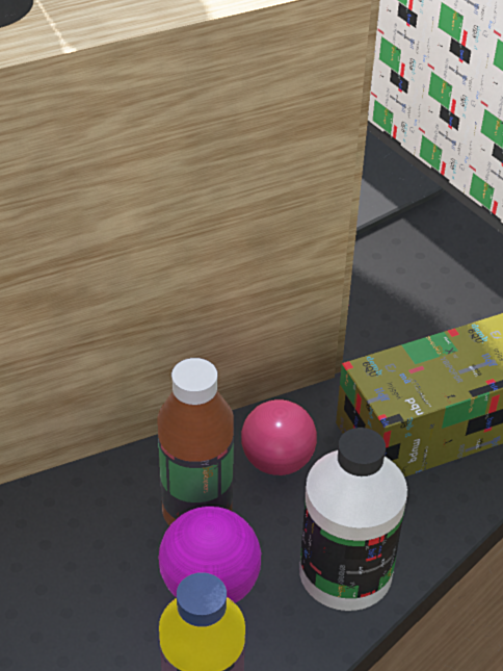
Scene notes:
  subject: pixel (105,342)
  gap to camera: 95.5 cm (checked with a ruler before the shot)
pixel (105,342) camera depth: 95.5 cm
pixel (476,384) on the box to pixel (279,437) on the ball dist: 15.9 cm
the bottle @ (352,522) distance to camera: 86.4 cm
